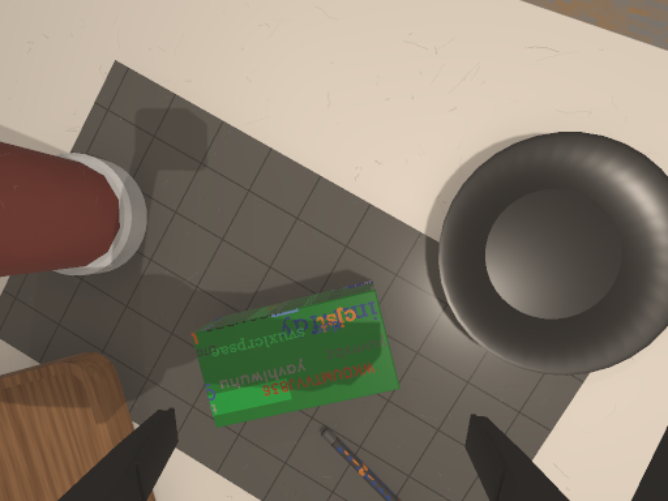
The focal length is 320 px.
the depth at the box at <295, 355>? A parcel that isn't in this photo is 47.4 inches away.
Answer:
7.9 inches
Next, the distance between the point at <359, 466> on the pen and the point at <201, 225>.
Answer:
8.5 inches
